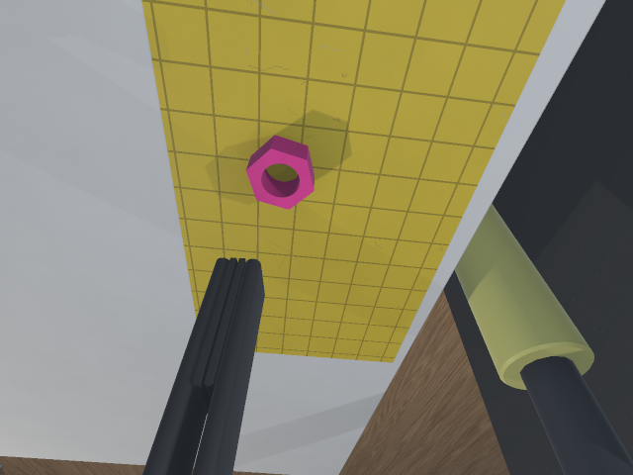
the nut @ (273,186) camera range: 23.1 centimeters
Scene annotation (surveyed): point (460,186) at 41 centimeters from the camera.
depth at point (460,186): 41 centimeters
